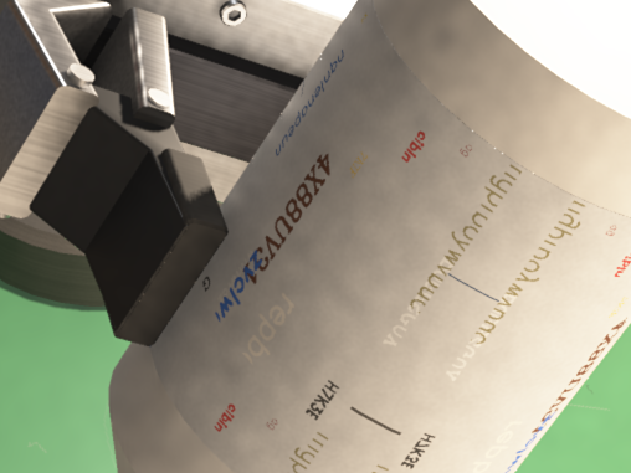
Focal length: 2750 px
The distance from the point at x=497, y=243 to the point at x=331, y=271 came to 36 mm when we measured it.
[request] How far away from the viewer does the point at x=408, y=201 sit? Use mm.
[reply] The depth is 545 mm.
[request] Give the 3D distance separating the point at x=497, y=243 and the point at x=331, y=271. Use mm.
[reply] It comes to 36 mm.
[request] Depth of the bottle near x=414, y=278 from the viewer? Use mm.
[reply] The depth is 549 mm.
